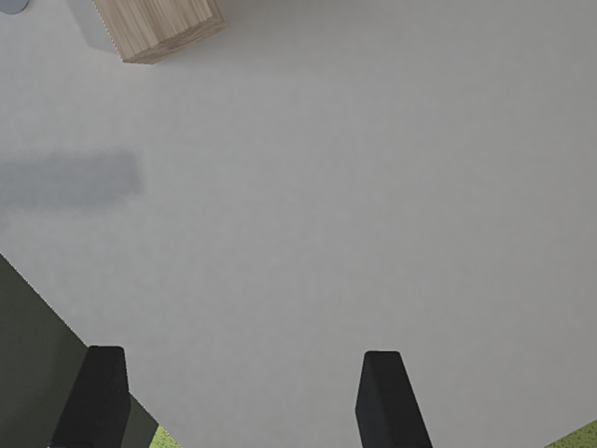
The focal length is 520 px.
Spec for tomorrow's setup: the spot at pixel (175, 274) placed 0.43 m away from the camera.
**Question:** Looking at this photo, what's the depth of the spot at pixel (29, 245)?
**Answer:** 0.32 m

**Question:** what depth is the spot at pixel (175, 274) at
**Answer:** 0.323 m

